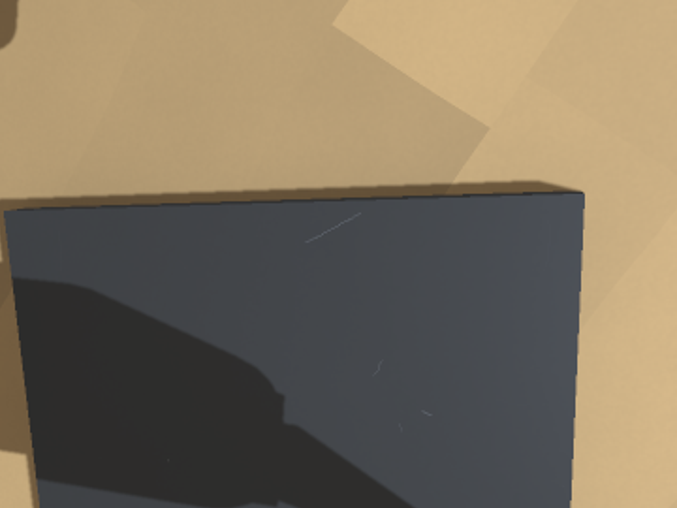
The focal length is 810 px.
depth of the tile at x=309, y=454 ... 0.13 m
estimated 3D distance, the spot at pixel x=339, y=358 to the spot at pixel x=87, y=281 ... 0.04 m
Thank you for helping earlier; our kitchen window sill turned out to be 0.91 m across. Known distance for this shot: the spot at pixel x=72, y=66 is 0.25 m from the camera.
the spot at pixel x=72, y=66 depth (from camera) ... 0.25 m
